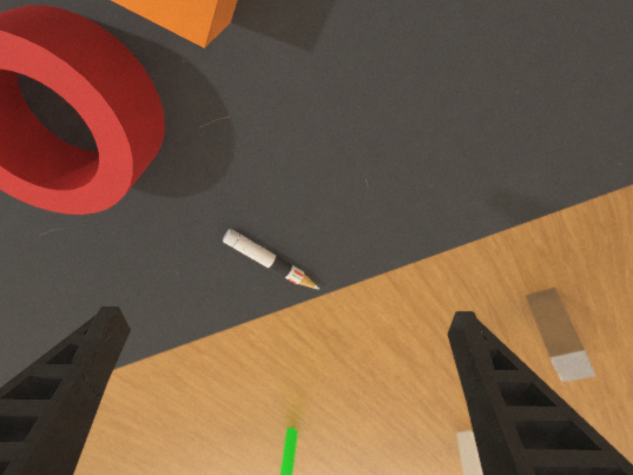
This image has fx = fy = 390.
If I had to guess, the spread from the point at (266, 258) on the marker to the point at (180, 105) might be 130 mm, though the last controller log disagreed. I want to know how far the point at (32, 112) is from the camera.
268 mm
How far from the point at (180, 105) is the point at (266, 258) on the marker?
136 mm
